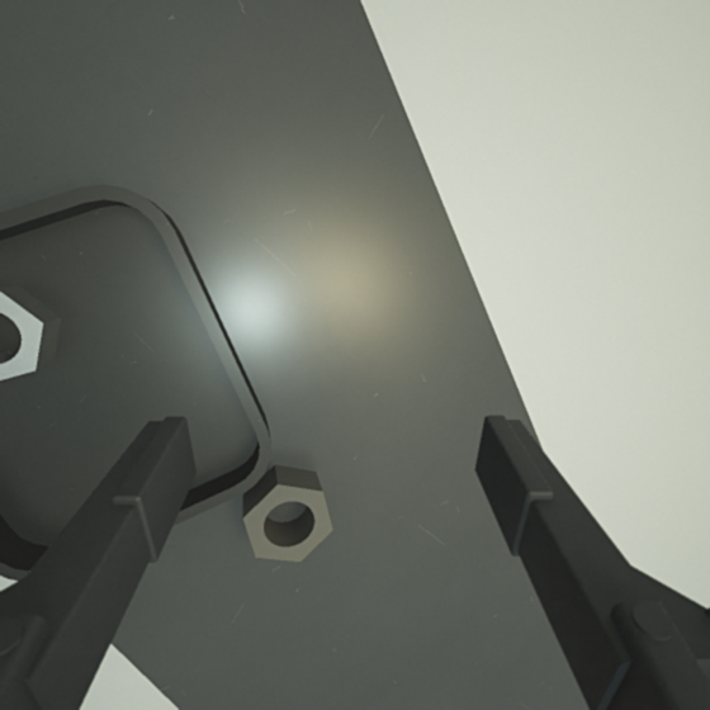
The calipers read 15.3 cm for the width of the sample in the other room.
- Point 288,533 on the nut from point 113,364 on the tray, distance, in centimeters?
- 11.6 cm
